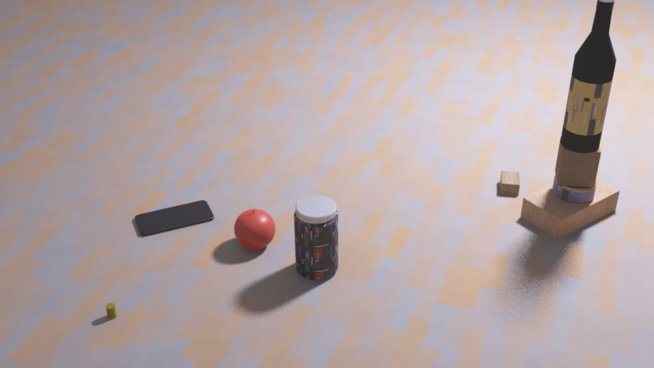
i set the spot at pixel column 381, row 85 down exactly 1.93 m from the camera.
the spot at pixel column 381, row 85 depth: 1.93 m
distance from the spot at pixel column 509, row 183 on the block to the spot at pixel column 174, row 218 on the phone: 0.62 m
